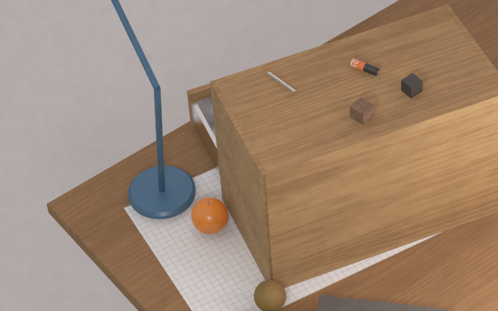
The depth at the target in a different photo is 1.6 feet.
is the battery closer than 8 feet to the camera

No.

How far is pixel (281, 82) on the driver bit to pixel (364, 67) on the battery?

0.5 feet.

